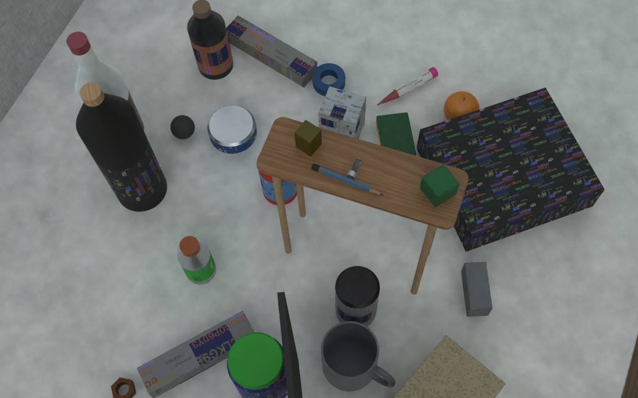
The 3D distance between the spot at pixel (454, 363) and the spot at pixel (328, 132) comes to 38.8 centimetres.
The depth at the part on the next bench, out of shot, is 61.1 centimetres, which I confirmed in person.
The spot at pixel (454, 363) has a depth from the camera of 114.2 centimetres.
